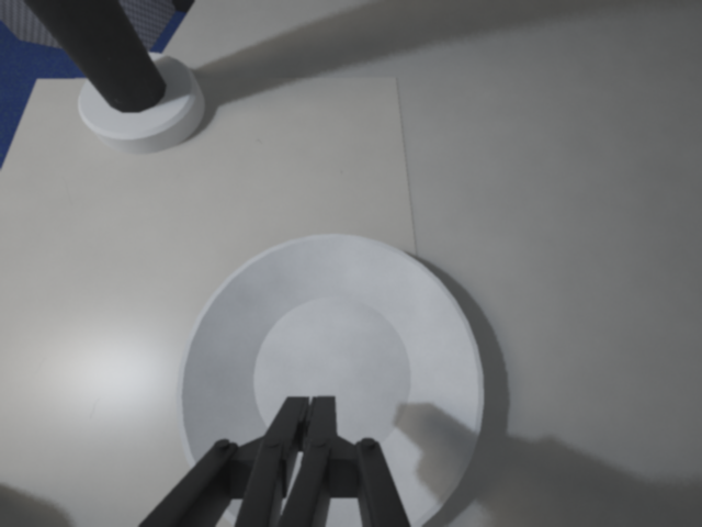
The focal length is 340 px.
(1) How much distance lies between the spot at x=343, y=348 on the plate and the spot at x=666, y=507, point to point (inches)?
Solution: 8
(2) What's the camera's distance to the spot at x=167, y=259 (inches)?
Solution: 9.3
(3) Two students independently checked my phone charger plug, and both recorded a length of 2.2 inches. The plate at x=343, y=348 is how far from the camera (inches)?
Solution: 8.4
